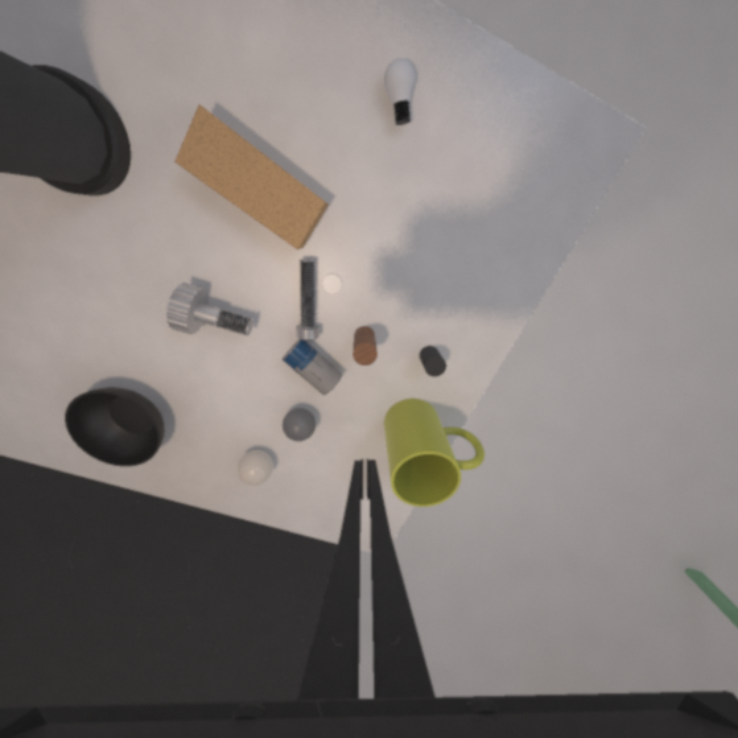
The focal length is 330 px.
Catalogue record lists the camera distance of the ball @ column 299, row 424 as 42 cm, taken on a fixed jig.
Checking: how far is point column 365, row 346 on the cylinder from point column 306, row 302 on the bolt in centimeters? 8.9 cm
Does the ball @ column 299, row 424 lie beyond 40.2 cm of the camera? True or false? True
